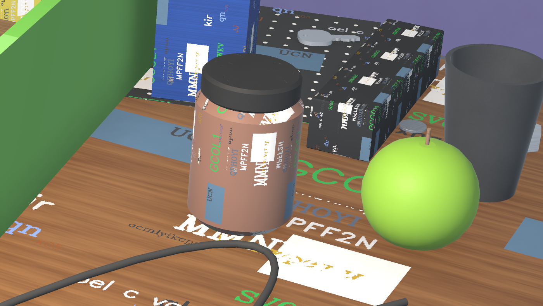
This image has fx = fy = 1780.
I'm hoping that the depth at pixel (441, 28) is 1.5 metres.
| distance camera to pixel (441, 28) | 1.722 metres |
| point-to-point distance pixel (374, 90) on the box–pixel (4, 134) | 0.293 metres |
